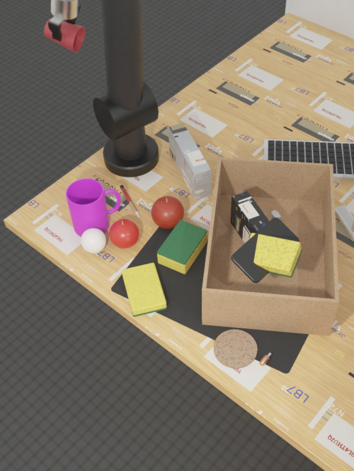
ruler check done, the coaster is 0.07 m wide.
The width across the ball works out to 0.04 m.
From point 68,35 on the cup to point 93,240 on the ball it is 0.45 m.
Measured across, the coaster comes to 0.07 m.
